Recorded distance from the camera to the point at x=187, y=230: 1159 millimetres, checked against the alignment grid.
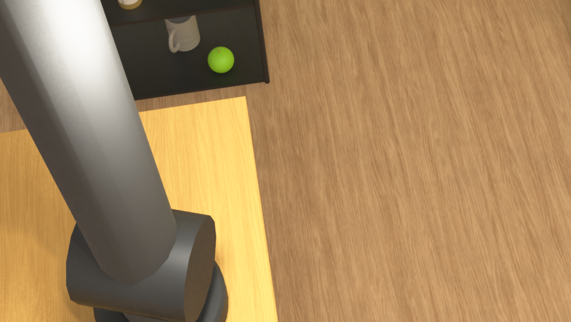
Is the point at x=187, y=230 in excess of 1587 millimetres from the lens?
no
